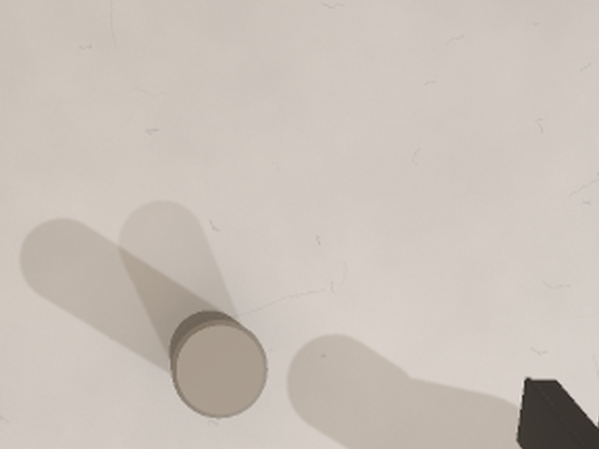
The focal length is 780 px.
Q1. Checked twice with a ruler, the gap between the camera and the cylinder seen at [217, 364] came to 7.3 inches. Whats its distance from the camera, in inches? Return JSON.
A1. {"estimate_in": 7.3}

